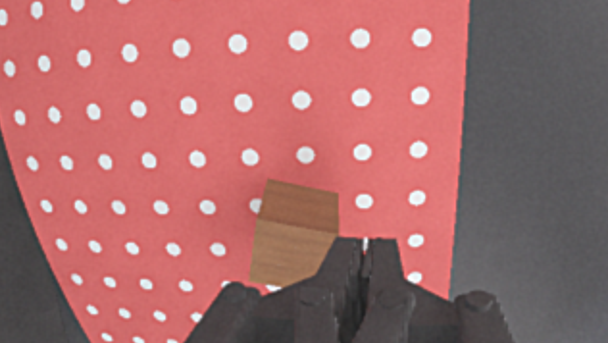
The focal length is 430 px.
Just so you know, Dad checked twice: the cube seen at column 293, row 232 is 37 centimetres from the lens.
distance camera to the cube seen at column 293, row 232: 37 centimetres
